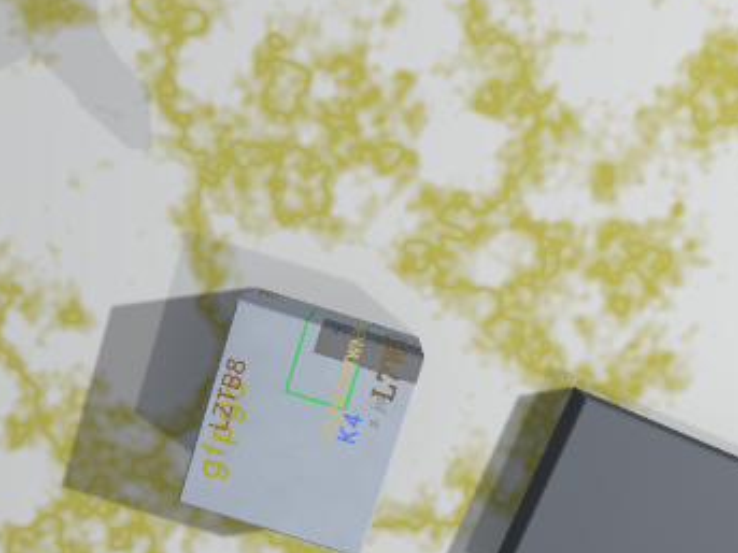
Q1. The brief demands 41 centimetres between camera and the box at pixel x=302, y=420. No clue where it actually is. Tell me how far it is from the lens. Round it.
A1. 32 centimetres.

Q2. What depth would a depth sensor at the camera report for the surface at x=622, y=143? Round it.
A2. 36 centimetres.

